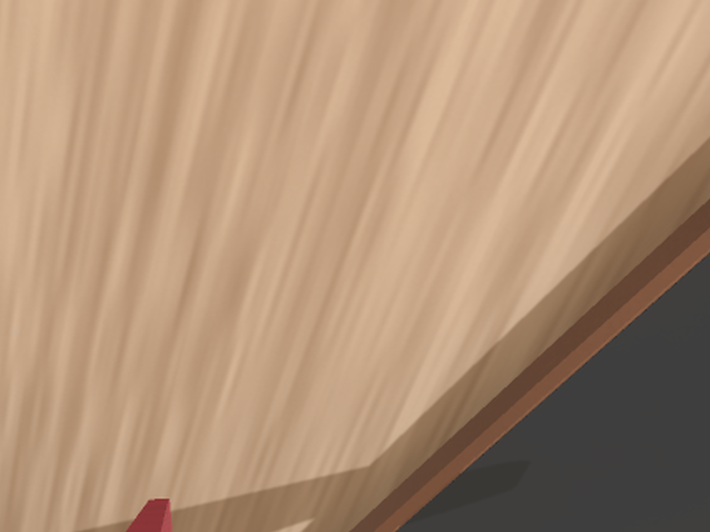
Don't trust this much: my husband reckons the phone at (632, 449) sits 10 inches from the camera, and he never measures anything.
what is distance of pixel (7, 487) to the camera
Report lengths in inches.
Approximately 6.4 inches
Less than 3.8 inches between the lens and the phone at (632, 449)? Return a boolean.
False
